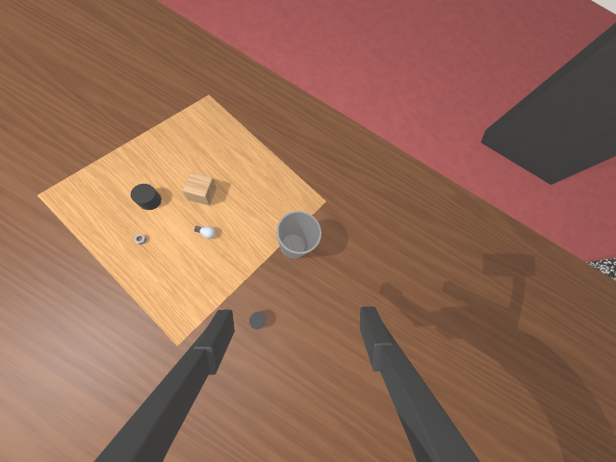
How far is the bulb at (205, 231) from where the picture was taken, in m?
0.441 m.
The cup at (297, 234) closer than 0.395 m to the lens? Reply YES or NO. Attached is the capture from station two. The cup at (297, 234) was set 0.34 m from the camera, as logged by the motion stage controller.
YES.
